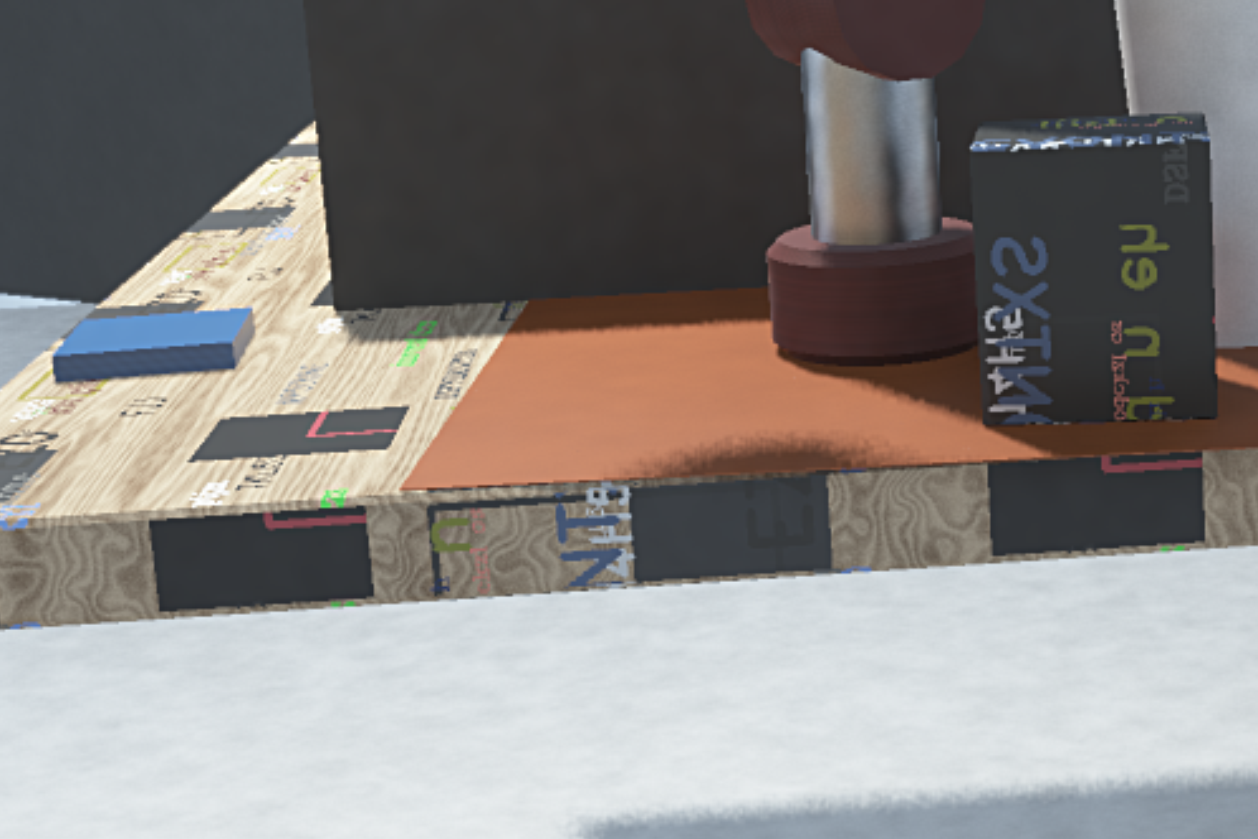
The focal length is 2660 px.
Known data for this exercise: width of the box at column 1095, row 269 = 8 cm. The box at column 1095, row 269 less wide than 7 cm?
No
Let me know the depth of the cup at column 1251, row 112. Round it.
99 cm
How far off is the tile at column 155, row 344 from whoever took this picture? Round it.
109 cm
